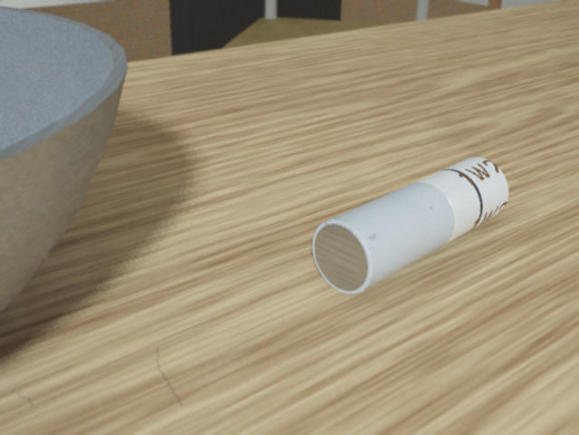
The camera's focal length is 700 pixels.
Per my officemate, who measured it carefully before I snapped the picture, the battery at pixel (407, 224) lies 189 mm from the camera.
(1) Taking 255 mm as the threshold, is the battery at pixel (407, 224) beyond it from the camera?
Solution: No
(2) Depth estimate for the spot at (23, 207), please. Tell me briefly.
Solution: 108 mm from the camera.
